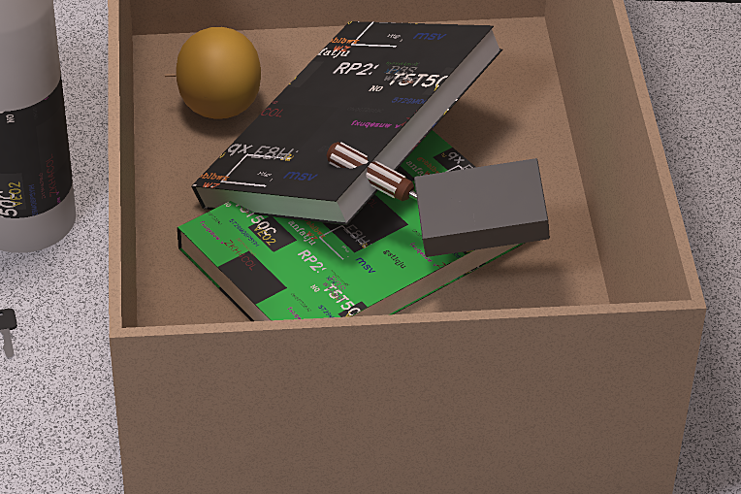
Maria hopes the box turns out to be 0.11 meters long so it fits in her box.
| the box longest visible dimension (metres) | 0.1 |
